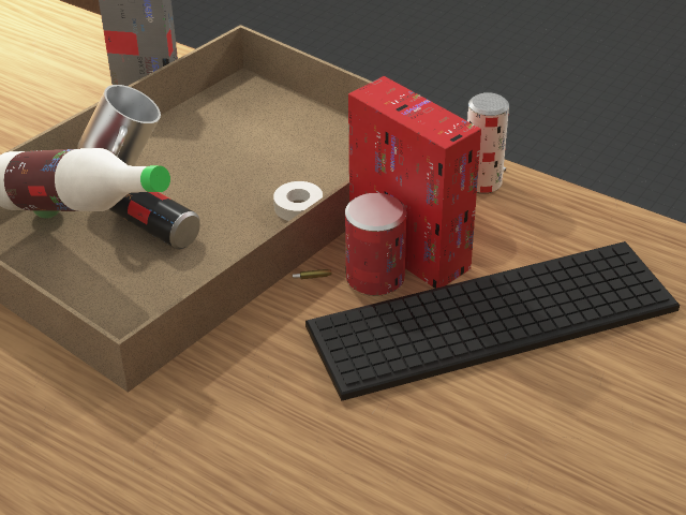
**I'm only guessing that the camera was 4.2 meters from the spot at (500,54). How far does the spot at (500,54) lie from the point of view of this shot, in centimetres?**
372

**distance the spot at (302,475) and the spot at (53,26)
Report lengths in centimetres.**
108

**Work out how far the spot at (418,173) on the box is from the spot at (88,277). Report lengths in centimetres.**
44

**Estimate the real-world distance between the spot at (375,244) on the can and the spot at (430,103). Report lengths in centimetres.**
18

